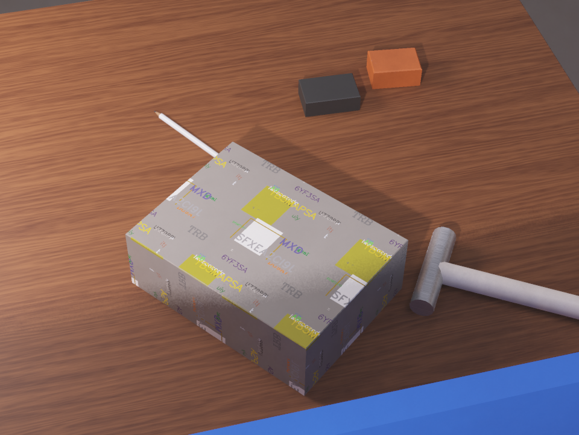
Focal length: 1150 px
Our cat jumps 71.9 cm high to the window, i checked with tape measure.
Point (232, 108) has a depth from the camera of 146.8 cm.
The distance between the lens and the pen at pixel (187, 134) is 142.5 cm.
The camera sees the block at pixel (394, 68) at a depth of 147.8 cm.
